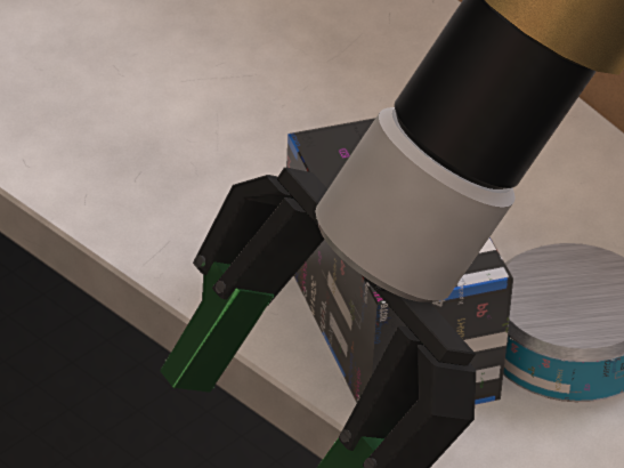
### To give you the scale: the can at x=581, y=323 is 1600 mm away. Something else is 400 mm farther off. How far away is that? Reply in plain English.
It works out to 2000 mm.

